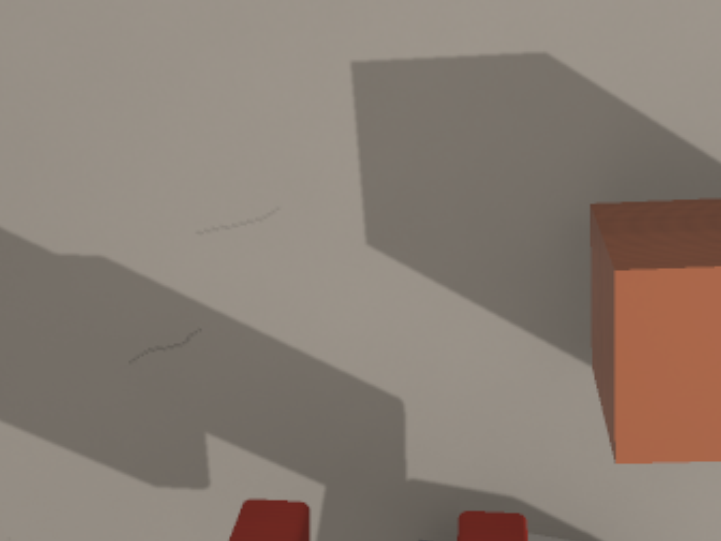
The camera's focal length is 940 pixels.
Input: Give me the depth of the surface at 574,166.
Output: Roughly 134mm
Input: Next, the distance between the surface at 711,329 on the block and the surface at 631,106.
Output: Roughly 36mm
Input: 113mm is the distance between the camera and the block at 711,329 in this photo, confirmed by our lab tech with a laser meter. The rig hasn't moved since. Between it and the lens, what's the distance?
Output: 113mm
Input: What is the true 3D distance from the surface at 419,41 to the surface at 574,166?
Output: Roughly 29mm
